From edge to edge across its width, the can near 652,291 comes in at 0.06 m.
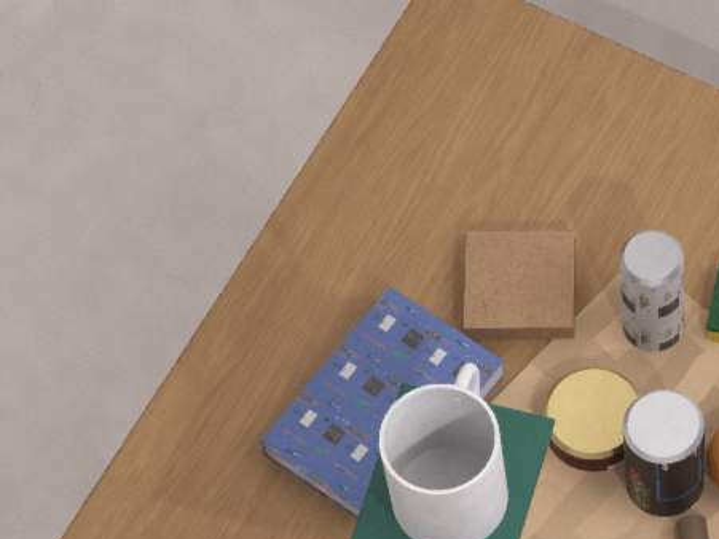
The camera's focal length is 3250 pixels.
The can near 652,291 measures 0.06 m across.
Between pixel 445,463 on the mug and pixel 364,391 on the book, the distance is 0.38 m.
